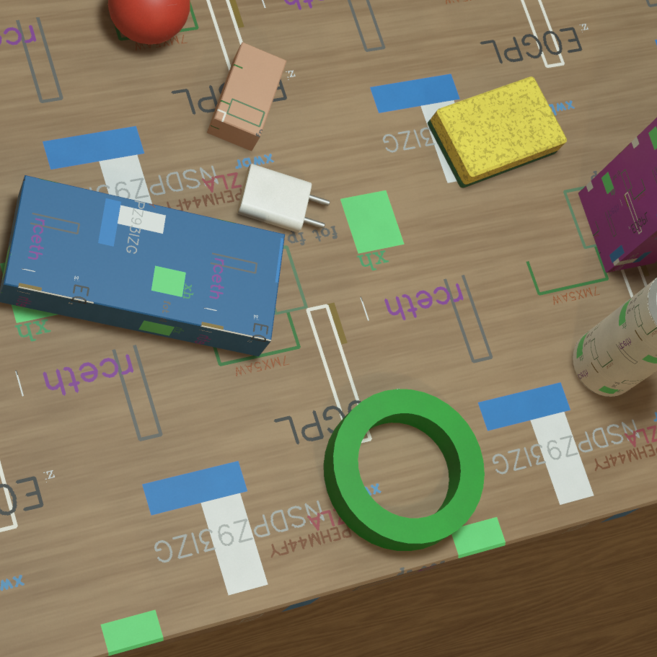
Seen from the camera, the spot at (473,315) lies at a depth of 1.32 m.
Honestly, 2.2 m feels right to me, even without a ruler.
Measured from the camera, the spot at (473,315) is 1.32 m away.
